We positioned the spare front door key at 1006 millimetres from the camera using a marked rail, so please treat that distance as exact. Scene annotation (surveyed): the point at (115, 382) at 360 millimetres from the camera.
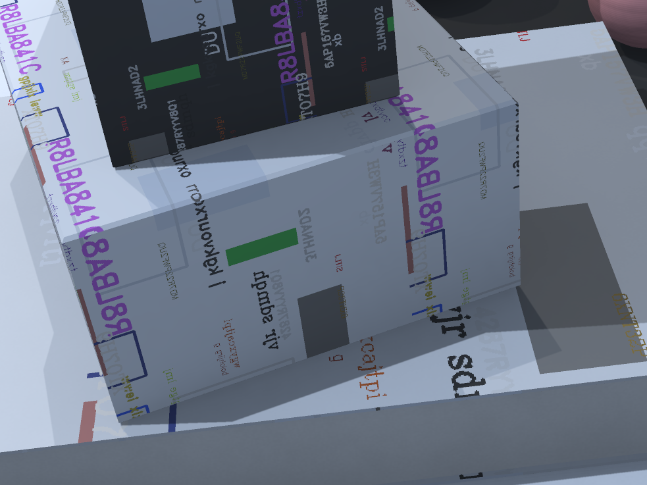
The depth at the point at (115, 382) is 360 millimetres.
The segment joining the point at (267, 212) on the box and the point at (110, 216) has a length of 44 millimetres.
